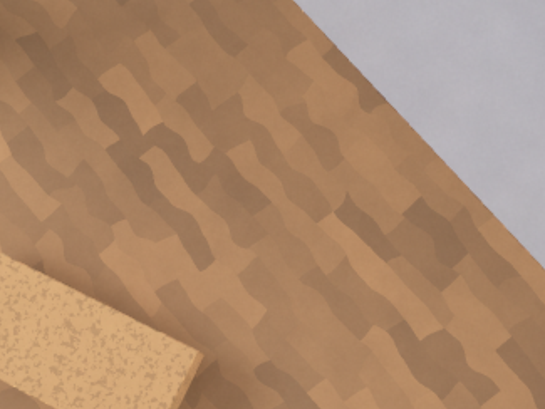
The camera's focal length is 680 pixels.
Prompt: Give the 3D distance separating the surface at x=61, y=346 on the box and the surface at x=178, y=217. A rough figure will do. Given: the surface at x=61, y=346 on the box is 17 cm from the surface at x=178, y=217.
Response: 17 cm

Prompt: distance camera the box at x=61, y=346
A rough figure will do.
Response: approximately 50 cm

